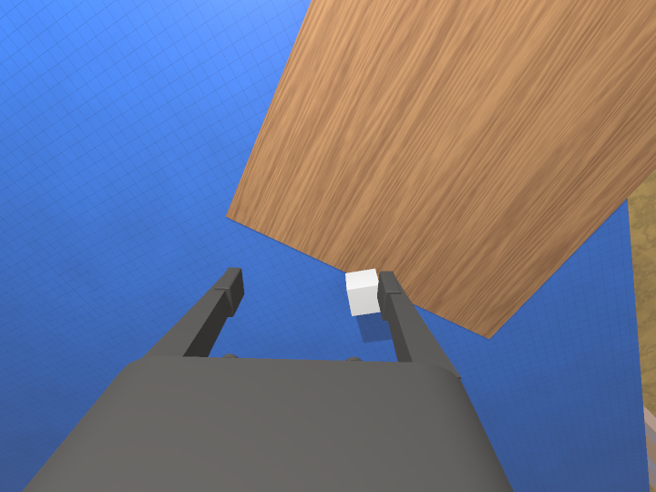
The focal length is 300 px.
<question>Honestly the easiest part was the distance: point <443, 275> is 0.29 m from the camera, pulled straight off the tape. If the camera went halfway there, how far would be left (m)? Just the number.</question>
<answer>0.145</answer>
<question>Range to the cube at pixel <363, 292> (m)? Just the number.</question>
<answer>0.265</answer>
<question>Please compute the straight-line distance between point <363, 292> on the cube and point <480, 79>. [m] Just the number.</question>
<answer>0.187</answer>
